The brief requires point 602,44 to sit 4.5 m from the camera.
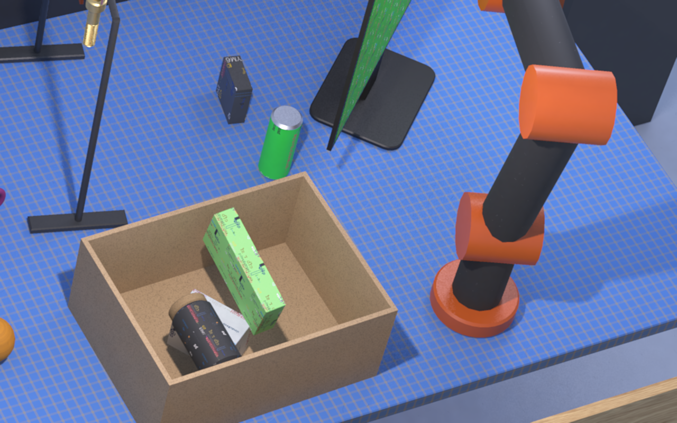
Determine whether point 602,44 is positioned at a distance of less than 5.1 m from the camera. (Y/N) N
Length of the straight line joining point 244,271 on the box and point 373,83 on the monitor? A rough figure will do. 0.7 m
